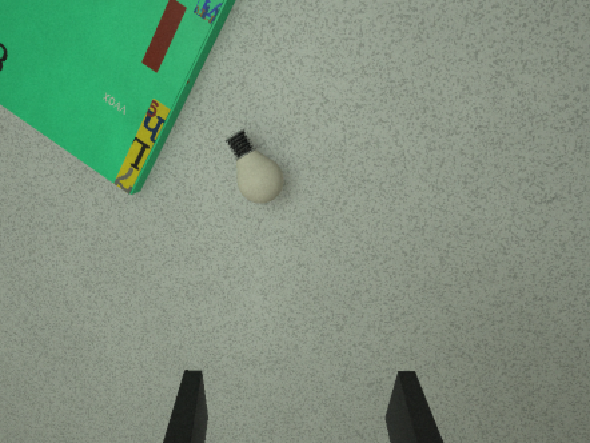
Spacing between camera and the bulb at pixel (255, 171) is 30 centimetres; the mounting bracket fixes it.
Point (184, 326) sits 38.3 centimetres from the camera.
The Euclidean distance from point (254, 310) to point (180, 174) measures 12.5 centimetres.
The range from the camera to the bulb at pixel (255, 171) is 30 centimetres.
